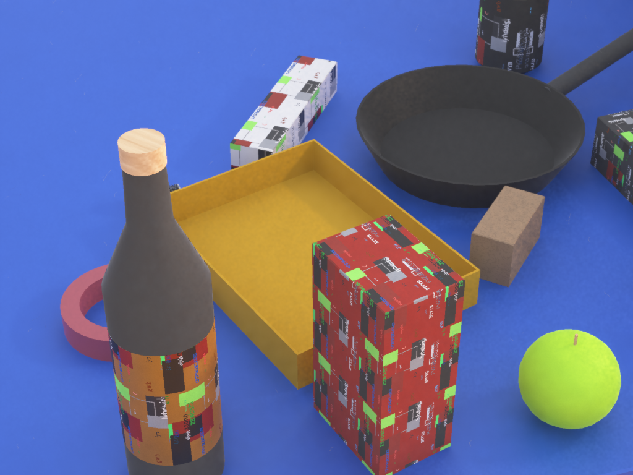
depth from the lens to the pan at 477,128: I'd estimate 52.7 in.
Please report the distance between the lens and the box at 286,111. Somewhere near 51.2 in.
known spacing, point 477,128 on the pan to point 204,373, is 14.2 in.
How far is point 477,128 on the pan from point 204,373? It's 14.2 in, as stated.
